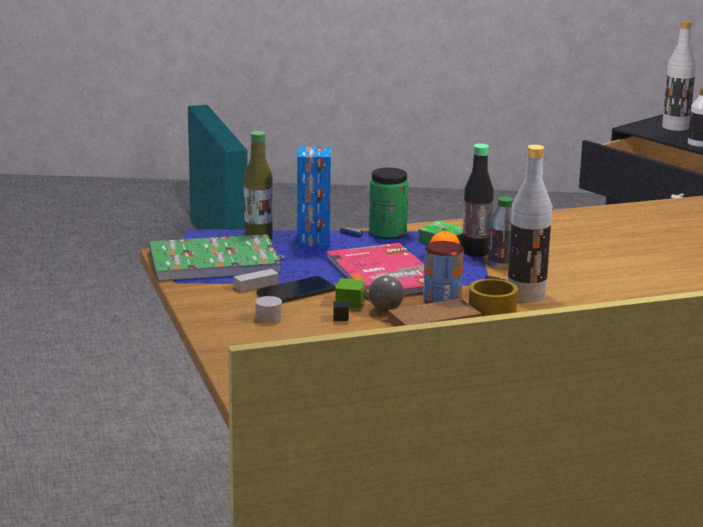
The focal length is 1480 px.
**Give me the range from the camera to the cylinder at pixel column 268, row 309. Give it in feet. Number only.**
9

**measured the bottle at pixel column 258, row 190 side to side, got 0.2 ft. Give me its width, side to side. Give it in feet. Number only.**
0.2

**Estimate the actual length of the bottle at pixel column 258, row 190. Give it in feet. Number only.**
0.8

